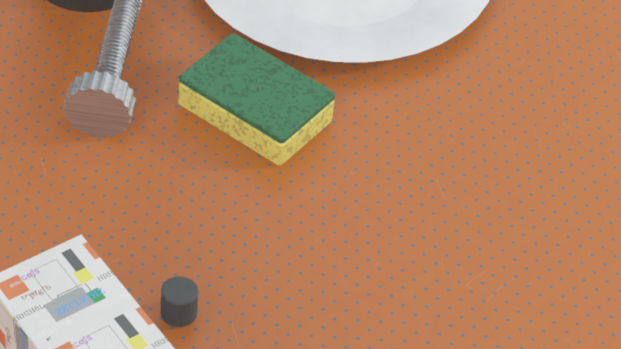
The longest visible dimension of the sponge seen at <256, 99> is 0.1 m.
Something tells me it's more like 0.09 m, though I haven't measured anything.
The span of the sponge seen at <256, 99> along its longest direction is 0.1 m.
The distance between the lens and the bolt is 1.3 m.
